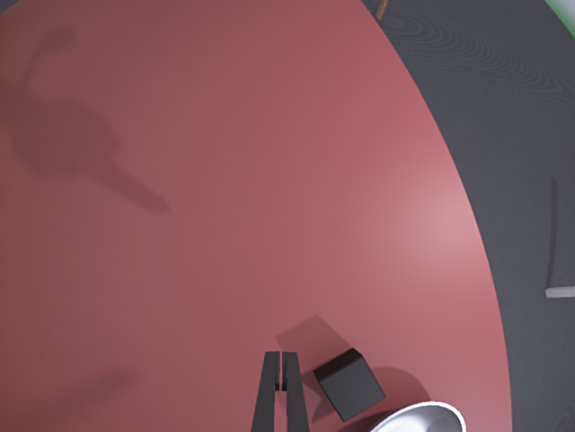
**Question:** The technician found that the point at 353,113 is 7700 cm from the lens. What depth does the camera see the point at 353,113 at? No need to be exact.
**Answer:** About 30 cm, going by the photo. Is 7700 cm a typo?

